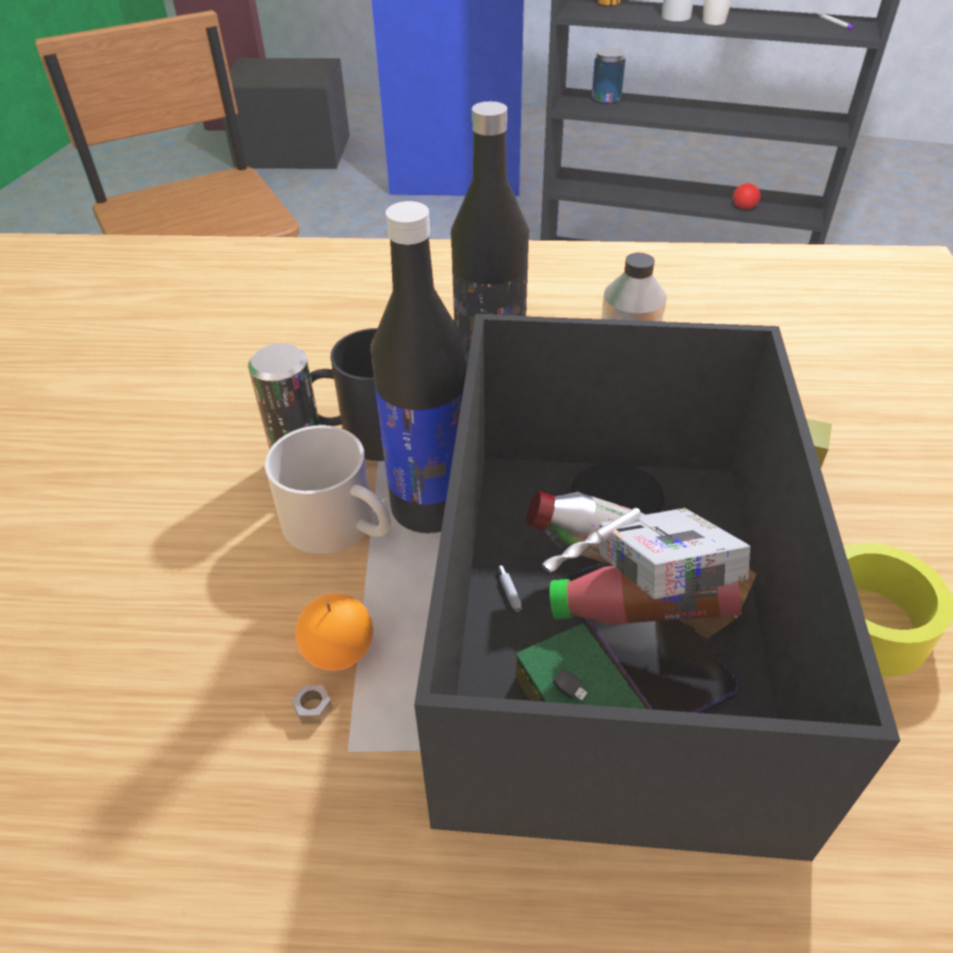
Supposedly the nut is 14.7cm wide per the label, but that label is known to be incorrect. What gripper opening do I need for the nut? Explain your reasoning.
Distance from the camera ~ 63.0 cm
Opposite edges: (296, 712), (328, 696)
Apparent span = sqrt((328 - 296)**2 + (712 - 696)**2) = 36 px
Focal length ~ 820 px
Physical span = distance from the camera * apparent span / focal length = 63.0 * 36 / 820 = 2.8 cm
